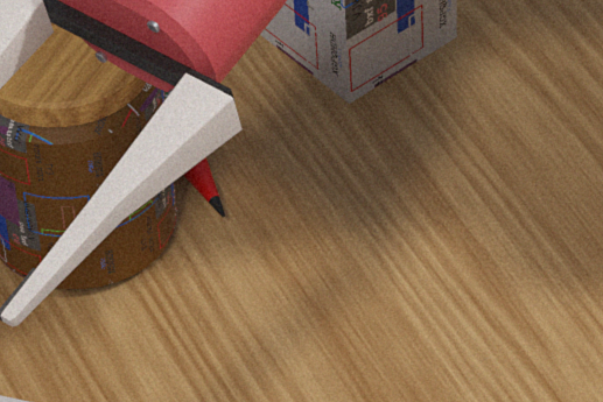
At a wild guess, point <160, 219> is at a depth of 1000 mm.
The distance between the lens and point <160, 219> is 1519 mm.
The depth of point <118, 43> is 1198 mm.
